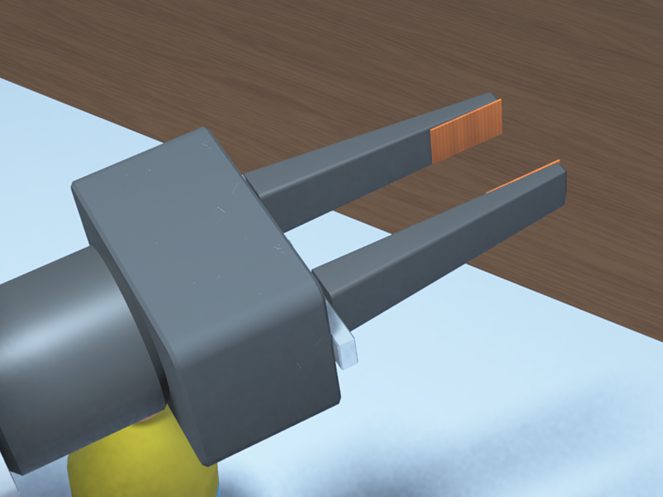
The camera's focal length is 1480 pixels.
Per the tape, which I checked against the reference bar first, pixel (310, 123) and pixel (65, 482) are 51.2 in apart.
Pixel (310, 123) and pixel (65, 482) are 51.2 in apart.
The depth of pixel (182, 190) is 18.2 in.
